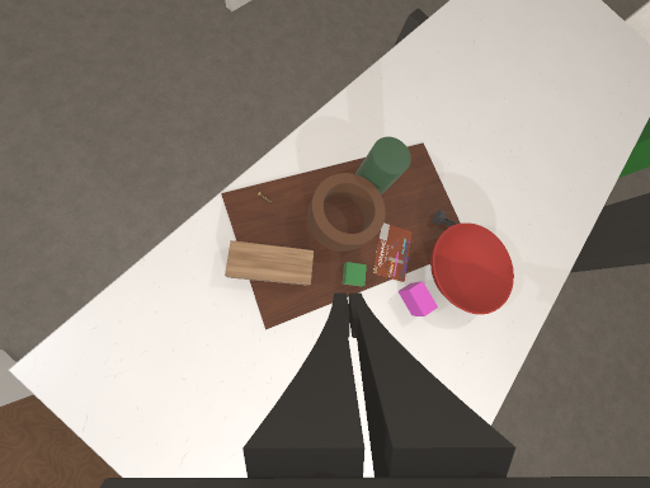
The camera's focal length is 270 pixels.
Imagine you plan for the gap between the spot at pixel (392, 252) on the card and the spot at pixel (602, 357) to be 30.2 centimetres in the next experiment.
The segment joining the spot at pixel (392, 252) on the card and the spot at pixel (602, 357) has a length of 194 centimetres.
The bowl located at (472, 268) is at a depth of 44.9 centimetres.
